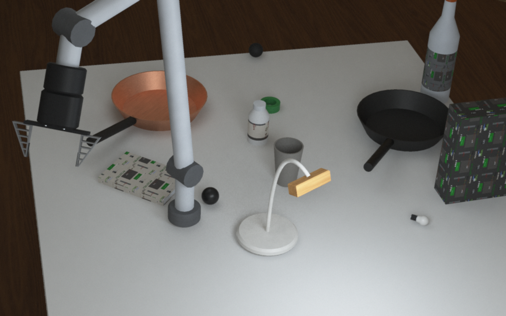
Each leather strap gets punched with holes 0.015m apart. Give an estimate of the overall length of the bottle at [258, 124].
roughly 0.11m
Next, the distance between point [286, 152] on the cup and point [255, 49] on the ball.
roughly 0.54m
